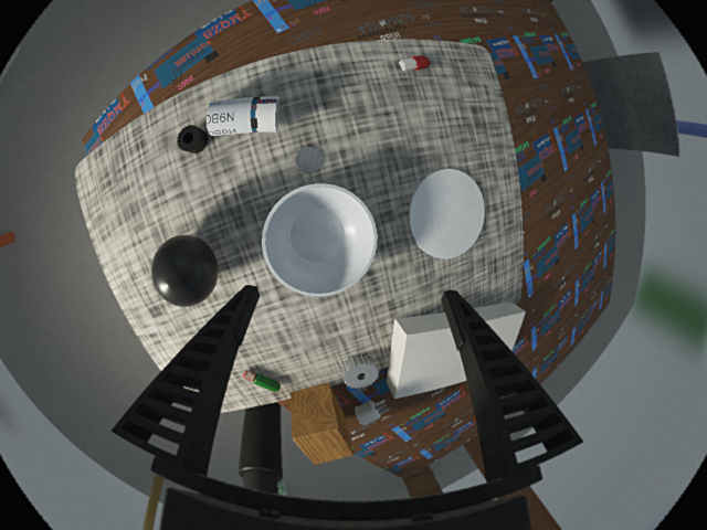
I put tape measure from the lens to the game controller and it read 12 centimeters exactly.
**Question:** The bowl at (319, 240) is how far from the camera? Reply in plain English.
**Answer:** Around 24.2 centimeters.

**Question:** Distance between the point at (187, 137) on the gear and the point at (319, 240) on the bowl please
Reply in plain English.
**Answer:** My estimate is 16.6 centimeters.

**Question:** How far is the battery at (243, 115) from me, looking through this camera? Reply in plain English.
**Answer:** I'd estimate 16.5 centimeters.

